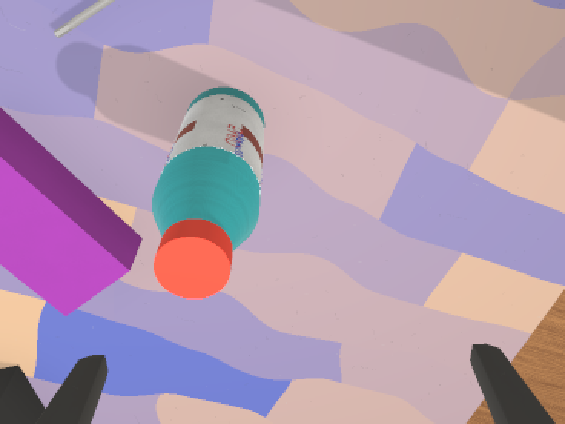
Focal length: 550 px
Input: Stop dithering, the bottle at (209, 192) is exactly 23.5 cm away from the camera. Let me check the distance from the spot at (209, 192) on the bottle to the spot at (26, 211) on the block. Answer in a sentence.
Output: The vector from the spot at (209, 192) on the bottle to the spot at (26, 211) on the block has a length of 15.9 cm.
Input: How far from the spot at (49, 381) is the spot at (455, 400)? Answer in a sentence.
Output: Taking depth into account, the spot at (455, 400) and the spot at (49, 381) are 33.3 cm apart.
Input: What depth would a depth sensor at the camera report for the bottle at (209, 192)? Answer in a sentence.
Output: The scene depth at the bottle at (209, 192) is 23.5 cm.
